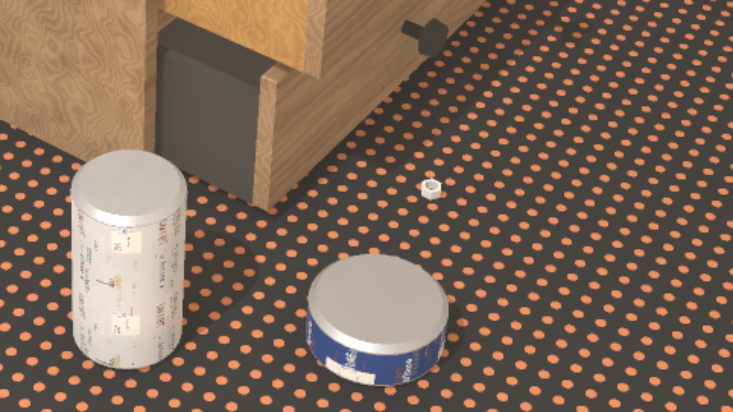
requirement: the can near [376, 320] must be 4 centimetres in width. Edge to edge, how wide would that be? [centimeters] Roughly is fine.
8 centimetres

